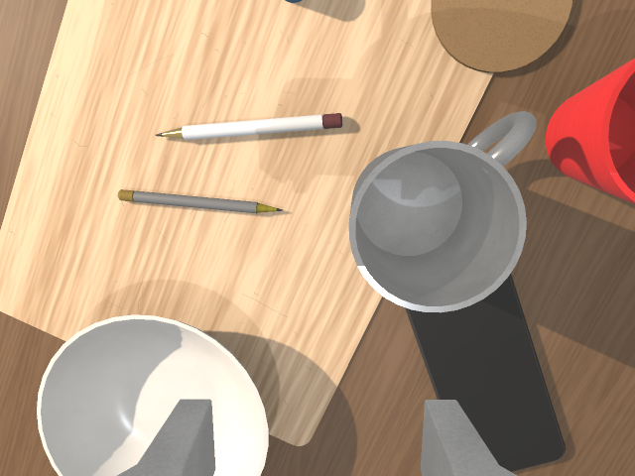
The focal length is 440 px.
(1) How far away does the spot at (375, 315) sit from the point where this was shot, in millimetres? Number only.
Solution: 329
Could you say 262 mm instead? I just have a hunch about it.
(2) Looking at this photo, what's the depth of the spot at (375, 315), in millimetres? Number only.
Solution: 329
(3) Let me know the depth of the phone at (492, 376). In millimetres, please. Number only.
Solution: 321
